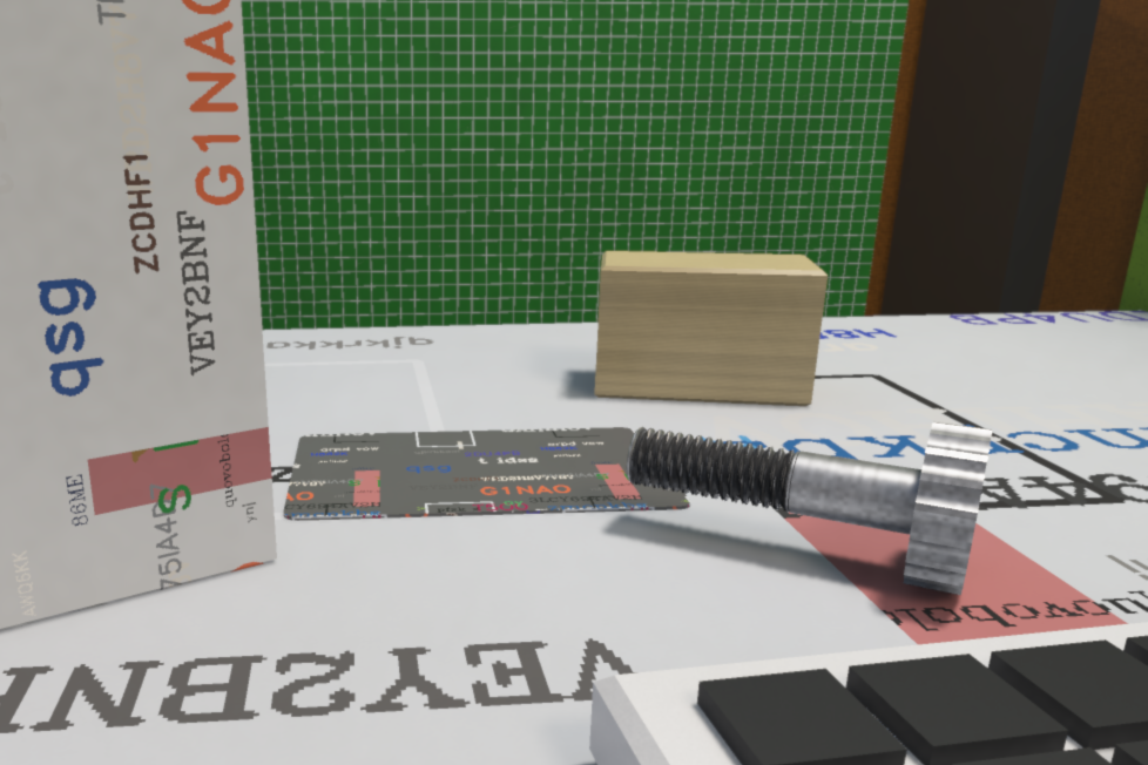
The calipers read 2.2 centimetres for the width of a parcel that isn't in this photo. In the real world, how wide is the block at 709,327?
4.1 centimetres
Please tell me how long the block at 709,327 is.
6 centimetres
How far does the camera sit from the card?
22.6 centimetres
